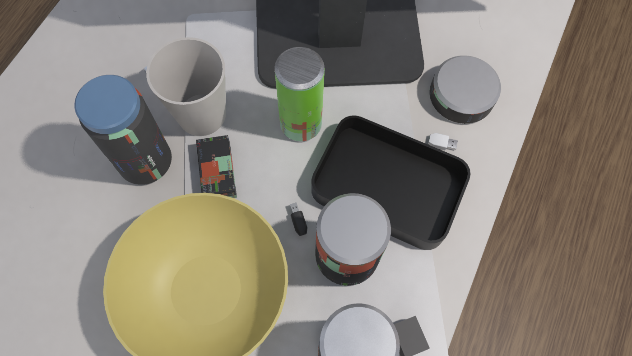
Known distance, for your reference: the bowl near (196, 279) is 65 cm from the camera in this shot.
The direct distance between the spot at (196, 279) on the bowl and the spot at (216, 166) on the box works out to 13.5 cm.
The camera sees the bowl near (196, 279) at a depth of 65 cm.
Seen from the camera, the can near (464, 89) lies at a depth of 71.4 cm.
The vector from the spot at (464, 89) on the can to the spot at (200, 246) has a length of 37.7 cm.
